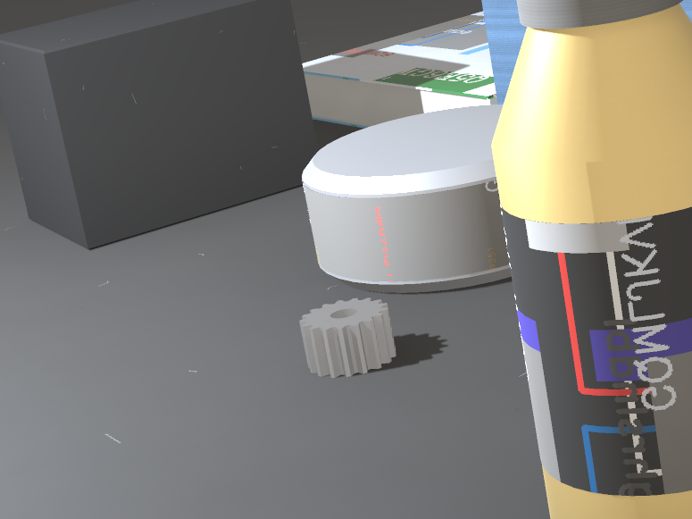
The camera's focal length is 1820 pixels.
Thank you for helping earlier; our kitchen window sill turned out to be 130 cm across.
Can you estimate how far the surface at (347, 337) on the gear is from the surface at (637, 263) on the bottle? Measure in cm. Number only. 15.3
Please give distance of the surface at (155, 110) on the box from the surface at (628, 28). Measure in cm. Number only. 33.4
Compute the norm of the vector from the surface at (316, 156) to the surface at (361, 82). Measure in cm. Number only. 18.7
